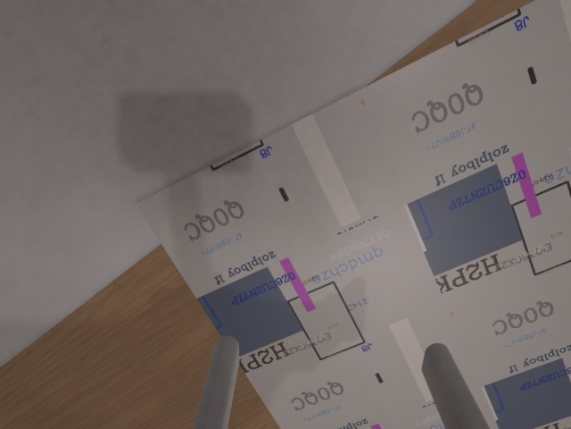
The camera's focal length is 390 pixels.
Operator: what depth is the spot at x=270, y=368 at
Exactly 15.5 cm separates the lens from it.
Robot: 15.5 cm
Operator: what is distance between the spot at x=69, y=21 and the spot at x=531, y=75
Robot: around 14 cm
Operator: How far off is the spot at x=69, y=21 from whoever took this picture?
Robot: around 11.7 cm
